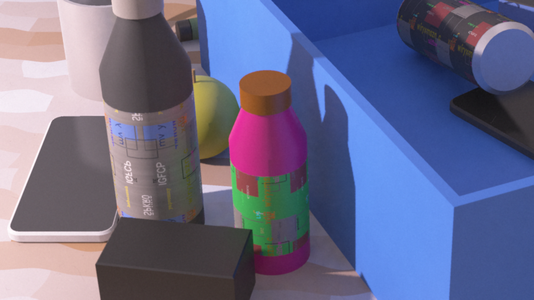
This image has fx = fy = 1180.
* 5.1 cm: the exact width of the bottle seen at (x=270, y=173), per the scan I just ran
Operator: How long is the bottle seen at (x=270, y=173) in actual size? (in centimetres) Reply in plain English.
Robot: The true length of the bottle seen at (x=270, y=173), not its pixel size, is 14.5 cm.
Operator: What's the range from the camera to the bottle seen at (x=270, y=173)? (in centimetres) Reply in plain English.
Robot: The range from the camera to the bottle seen at (x=270, y=173) is 76.9 cm.
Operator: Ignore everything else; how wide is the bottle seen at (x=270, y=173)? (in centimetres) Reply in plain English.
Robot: Width-wise, the bottle seen at (x=270, y=173) comes in at 5.1 cm.
